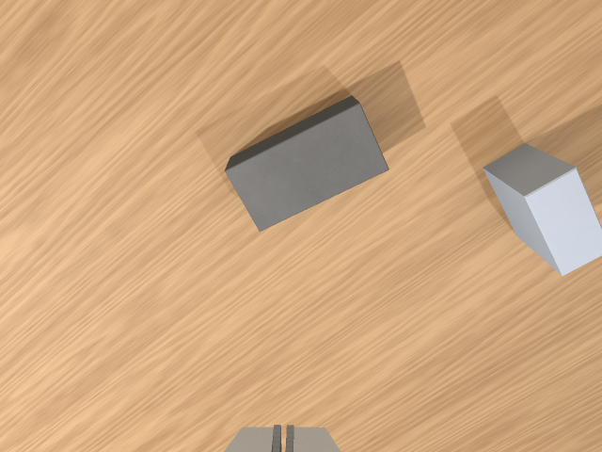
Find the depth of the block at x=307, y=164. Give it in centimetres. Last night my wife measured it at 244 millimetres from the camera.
24.4
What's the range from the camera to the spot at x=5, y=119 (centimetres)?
26
